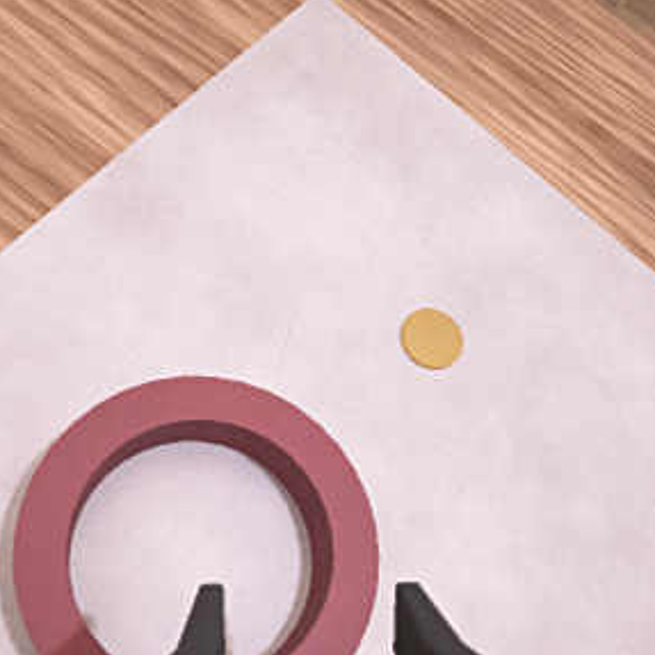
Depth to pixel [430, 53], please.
about 0.336 m

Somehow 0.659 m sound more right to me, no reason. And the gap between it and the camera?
about 0.336 m

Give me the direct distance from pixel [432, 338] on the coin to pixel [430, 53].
about 0.133 m

